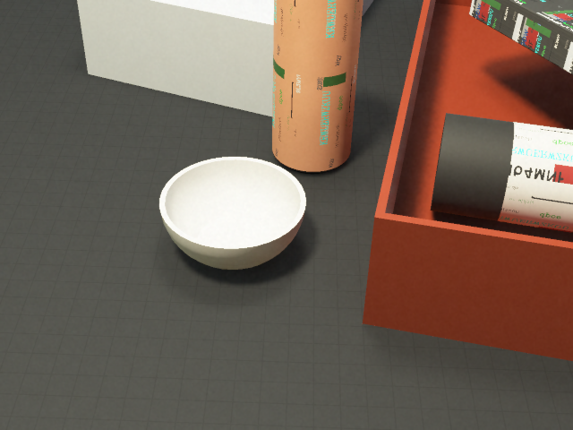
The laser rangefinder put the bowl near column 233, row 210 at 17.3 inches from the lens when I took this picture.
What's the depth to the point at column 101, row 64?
21.3 inches
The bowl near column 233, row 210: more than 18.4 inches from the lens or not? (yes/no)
no
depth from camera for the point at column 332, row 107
17.5 inches
